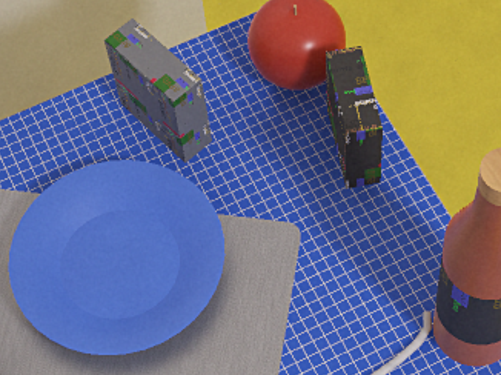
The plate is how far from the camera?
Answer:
About 1.028 m.
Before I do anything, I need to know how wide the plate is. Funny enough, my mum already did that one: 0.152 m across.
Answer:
0.152 m.
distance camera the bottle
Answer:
About 0.823 m.
